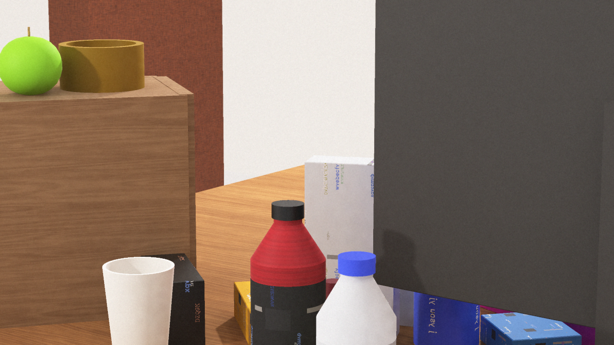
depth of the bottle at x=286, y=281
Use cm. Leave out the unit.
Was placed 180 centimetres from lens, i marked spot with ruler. 180
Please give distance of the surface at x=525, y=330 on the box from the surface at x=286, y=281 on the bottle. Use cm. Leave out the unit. 37.5
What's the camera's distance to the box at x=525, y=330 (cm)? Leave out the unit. 197.1
